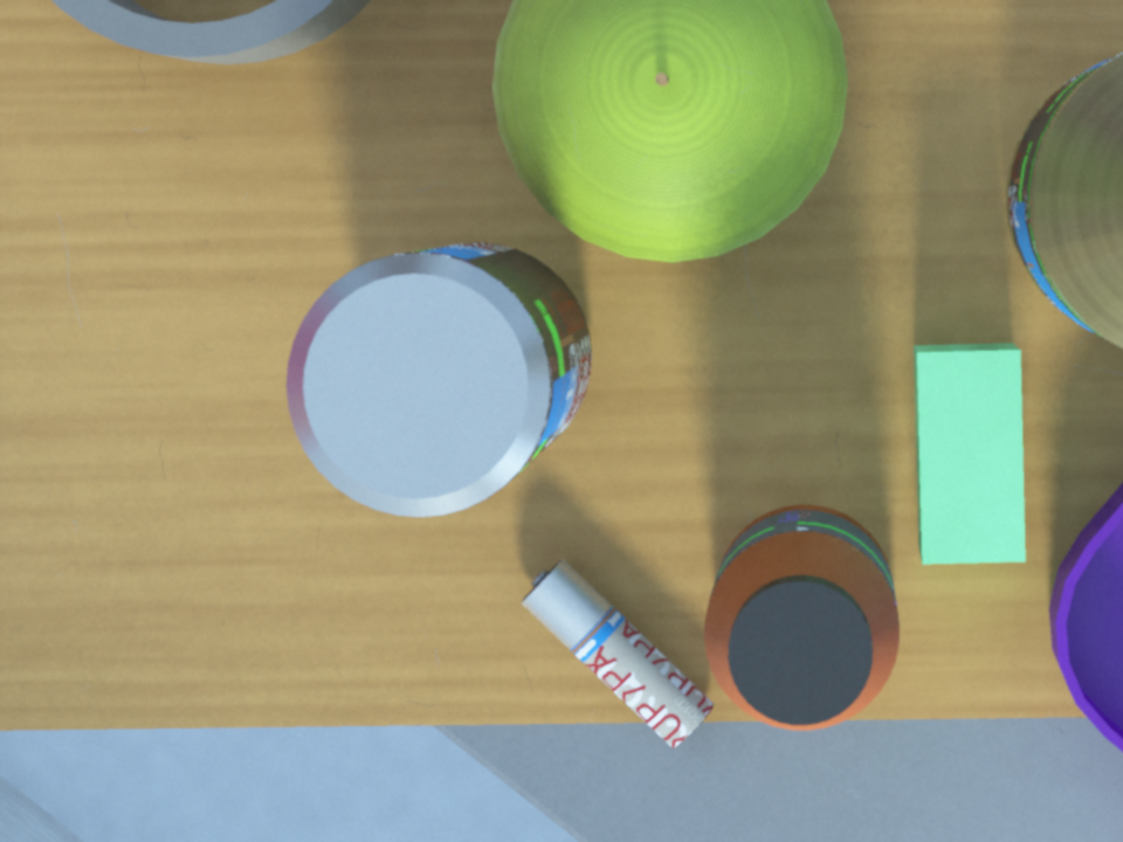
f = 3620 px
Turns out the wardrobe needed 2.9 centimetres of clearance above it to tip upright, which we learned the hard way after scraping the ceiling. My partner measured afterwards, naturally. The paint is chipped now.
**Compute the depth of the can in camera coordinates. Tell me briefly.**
Roughly 72.1 centimetres from the viewpoint.

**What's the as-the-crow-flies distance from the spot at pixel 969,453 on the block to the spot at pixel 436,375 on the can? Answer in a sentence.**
The distance is about 14.9 centimetres.

